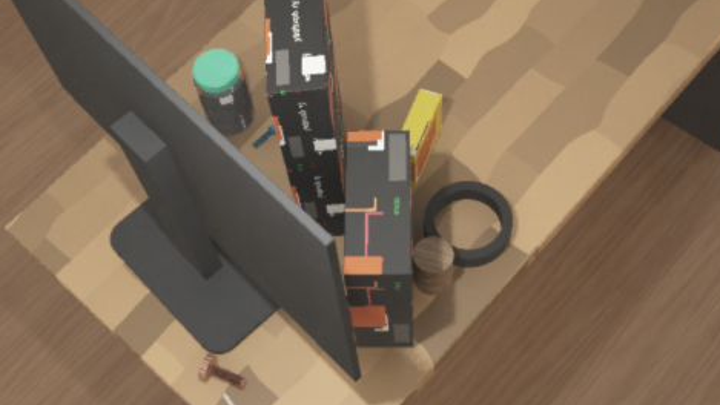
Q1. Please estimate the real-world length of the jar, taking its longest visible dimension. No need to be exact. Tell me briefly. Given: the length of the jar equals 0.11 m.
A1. 0.11 m end to end.

